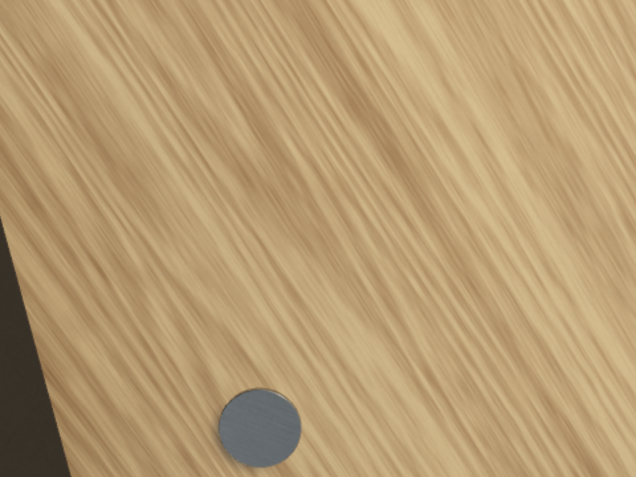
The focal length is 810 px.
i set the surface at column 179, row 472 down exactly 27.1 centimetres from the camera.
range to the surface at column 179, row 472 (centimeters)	27.1
